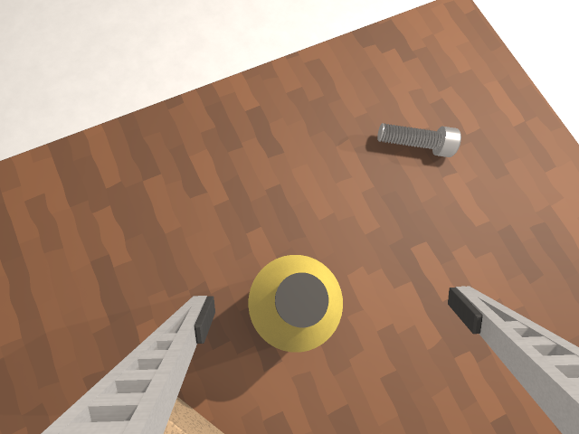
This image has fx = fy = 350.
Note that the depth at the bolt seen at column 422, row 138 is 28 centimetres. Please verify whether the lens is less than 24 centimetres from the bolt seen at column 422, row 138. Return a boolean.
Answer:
false
